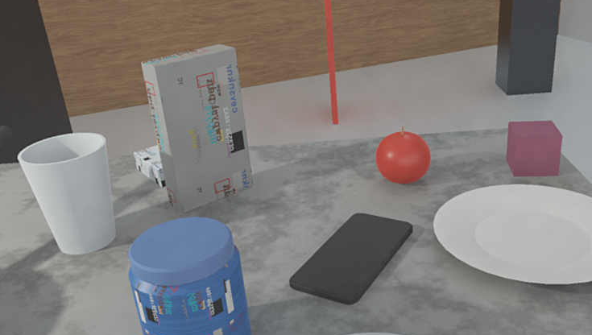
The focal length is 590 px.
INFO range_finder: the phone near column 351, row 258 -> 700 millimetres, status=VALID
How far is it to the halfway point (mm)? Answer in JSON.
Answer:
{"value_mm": 350}
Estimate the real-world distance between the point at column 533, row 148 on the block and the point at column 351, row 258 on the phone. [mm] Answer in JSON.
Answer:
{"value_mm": 348}
